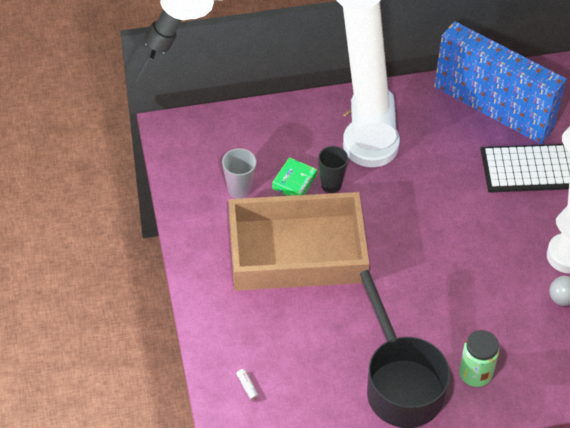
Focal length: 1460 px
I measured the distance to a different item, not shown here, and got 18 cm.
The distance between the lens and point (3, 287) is 409 cm.
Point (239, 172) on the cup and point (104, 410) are 85 cm apart.
